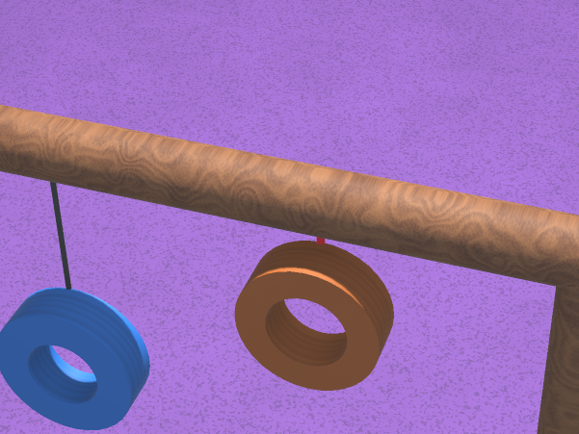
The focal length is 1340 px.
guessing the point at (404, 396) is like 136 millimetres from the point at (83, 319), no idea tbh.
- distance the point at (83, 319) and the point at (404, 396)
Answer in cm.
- 18.1 centimeters
